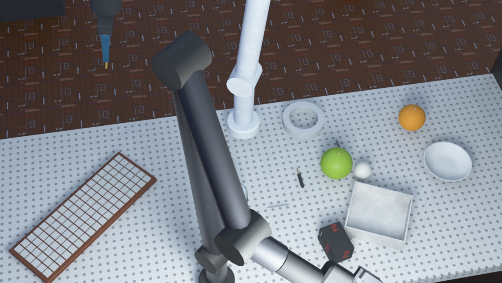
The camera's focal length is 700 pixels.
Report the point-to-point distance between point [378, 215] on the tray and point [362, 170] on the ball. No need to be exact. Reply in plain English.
The Euclidean distance from point [378, 215] on the tray to point [362, 170] on the ball measures 0.1 metres.
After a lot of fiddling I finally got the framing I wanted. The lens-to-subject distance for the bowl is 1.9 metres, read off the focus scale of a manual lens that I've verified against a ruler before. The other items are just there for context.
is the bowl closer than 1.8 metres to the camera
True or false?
False.
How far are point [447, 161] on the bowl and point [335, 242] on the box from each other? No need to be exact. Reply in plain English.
From point [447, 161] on the bowl to point [335, 242] on the box it is 0.4 metres.
